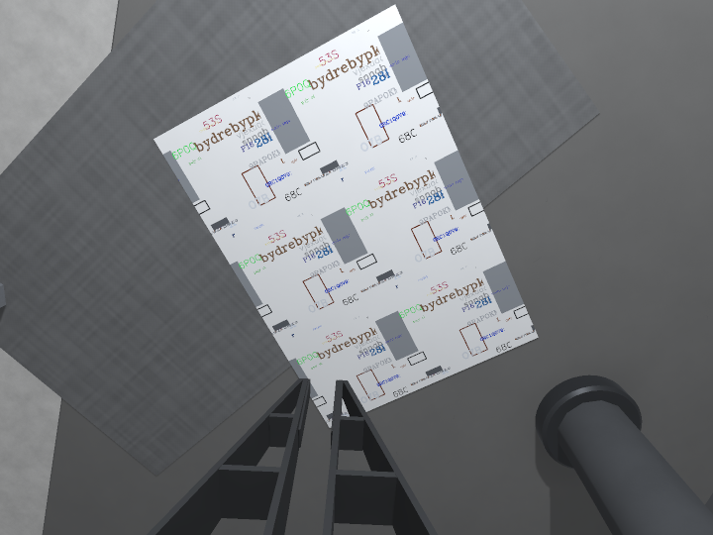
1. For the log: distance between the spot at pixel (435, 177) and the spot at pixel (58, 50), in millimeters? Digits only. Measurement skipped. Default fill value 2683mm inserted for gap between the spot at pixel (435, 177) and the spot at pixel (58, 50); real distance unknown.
1225
